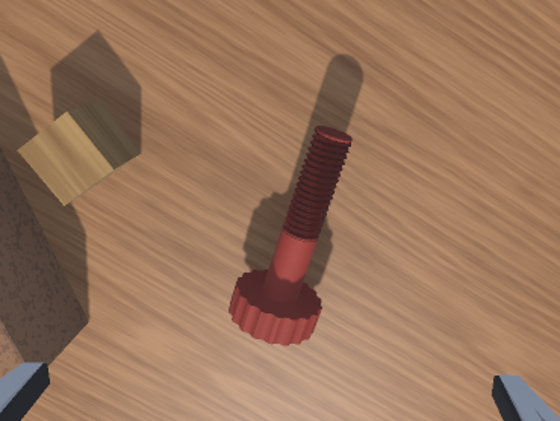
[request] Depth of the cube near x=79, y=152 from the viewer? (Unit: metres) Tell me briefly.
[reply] It's about 0.219 m away.
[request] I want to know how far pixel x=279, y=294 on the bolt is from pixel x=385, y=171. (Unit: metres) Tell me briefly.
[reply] They're about 0.068 m apart.
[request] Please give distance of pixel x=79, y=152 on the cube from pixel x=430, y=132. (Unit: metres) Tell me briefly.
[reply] 0.14 m
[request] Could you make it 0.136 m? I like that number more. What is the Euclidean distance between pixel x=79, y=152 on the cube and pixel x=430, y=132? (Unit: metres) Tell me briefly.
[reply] That's roughly 0.14 m.
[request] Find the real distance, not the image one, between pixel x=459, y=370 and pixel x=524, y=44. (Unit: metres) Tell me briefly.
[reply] ~0.151 m
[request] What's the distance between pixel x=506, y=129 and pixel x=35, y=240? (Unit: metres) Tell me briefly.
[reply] It's about 0.211 m.
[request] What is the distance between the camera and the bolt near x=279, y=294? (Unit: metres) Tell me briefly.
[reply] The camera is 0.227 m from the bolt near x=279, y=294.
